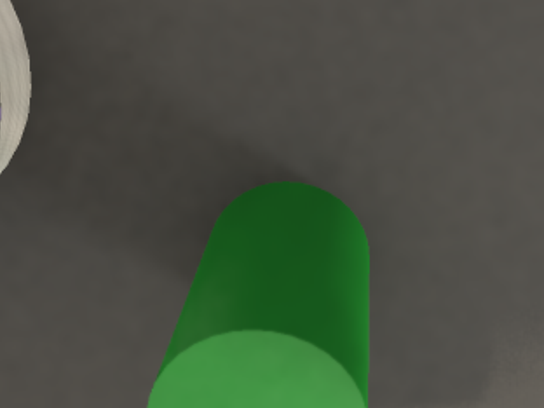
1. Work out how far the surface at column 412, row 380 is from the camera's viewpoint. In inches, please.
7.5
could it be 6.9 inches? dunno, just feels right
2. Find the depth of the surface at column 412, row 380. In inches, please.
7.5
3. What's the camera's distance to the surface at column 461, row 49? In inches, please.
6.5
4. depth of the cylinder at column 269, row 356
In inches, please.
5.1
